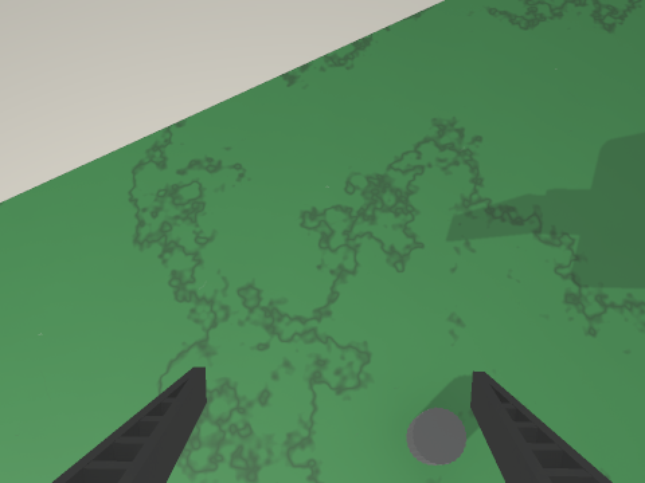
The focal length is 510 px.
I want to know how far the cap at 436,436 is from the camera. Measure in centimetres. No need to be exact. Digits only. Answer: 24
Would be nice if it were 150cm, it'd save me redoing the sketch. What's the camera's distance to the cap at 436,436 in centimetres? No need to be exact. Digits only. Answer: 24
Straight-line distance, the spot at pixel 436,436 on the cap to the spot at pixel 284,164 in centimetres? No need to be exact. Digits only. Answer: 19
